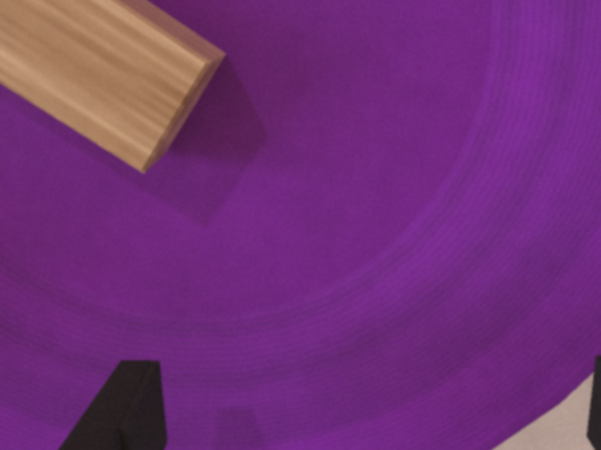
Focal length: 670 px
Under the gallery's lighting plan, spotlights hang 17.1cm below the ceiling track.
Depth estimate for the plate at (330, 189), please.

17.5cm, roughly.

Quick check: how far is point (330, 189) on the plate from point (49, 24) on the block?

Somewhere around 7.6cm.

